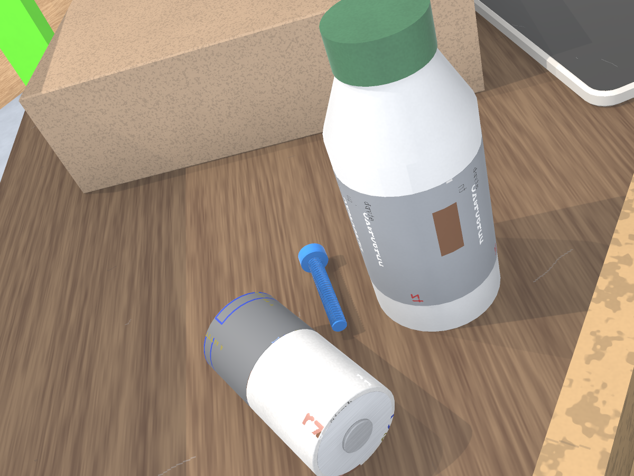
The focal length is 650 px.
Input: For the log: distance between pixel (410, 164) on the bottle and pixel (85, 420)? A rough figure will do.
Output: Roughly 0.16 metres.
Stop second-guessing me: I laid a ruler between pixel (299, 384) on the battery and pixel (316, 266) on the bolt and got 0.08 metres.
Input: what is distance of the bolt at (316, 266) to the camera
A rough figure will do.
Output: Roughly 0.28 metres.
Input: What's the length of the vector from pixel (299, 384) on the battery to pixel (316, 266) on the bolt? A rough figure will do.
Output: 0.08 metres.
